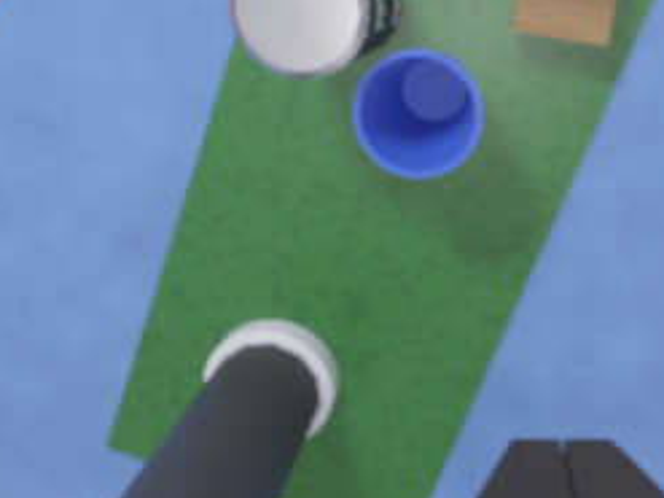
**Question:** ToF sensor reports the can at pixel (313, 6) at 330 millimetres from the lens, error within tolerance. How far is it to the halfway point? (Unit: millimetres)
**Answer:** 165

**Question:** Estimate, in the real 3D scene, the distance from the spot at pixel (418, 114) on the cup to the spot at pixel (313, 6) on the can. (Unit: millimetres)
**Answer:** 141

